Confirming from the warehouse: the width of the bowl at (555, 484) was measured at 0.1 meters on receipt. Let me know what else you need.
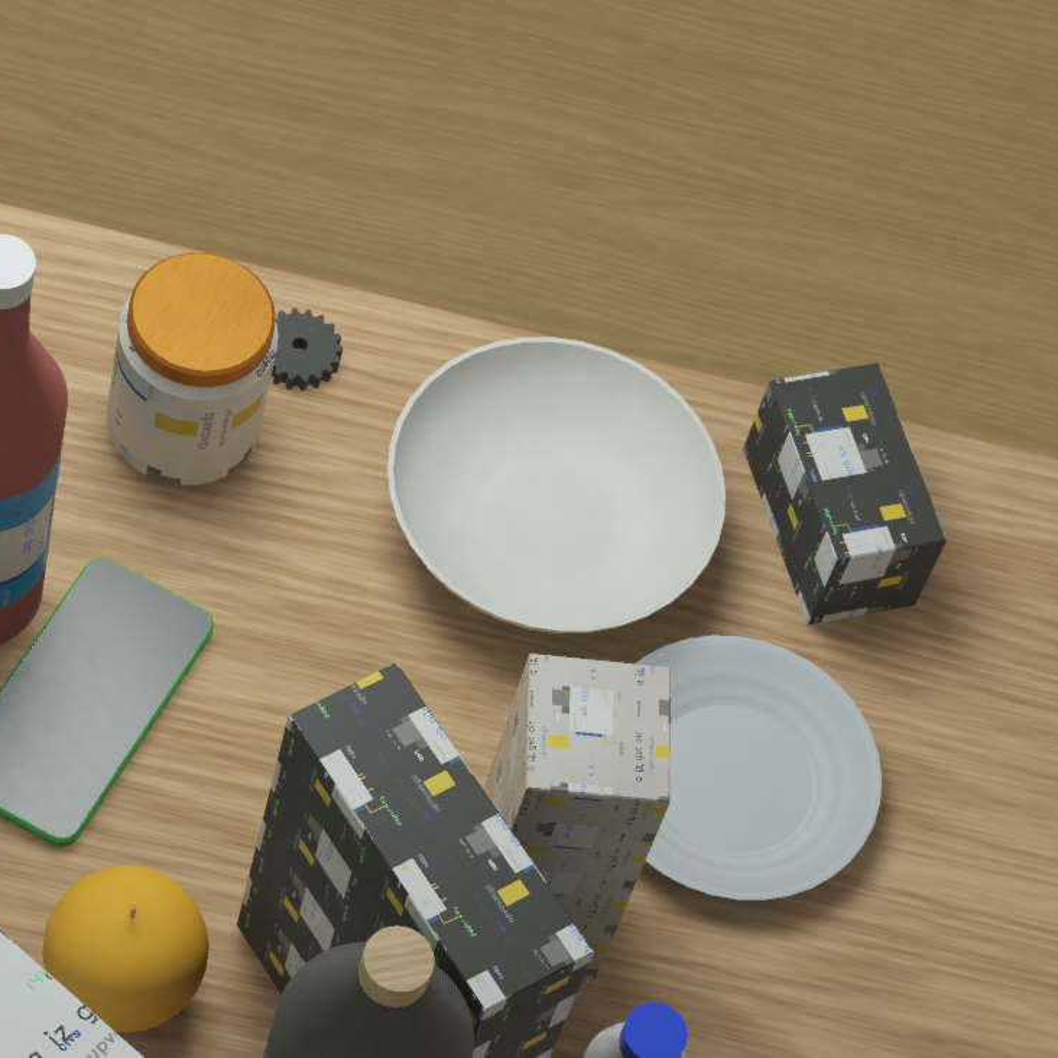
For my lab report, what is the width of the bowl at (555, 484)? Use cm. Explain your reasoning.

Actual size ~ 10.0 cm (your figure)
Answer: 10.0 cm
